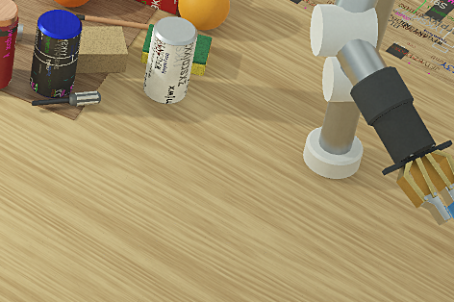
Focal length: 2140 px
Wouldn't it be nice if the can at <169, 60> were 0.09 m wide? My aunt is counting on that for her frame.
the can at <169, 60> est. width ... 0.06 m
